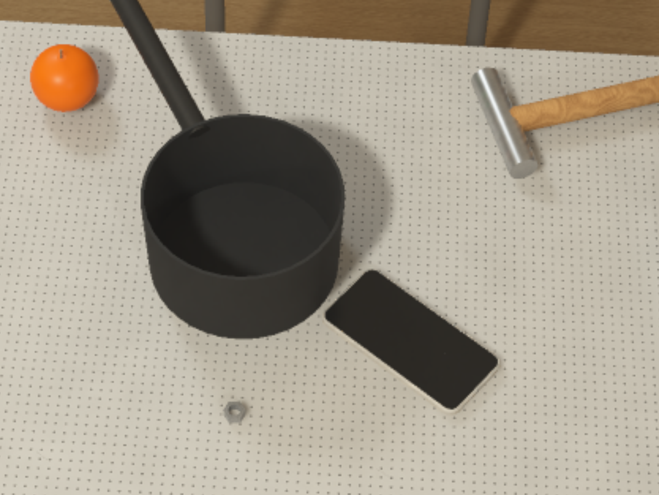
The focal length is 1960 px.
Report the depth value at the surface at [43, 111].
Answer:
Approximately 1.79 metres
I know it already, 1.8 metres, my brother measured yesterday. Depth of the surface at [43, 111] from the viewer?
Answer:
1.8 metres
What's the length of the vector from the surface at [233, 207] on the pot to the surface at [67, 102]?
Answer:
Approximately 0.18 metres
